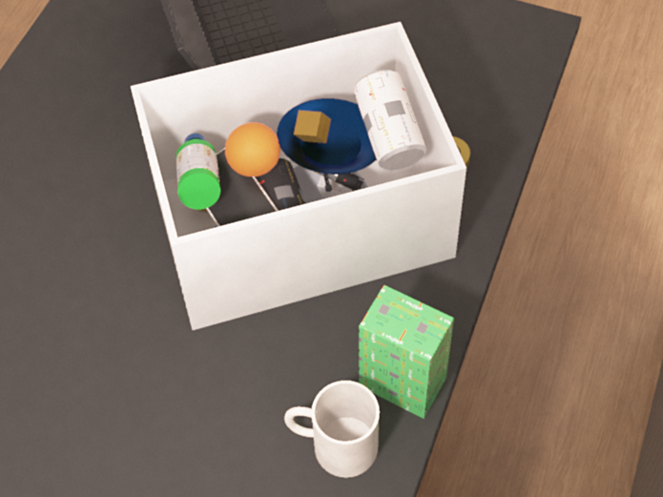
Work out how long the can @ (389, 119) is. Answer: 0.13 metres
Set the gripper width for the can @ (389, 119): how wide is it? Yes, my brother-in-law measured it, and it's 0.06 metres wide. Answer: 0.06 metres
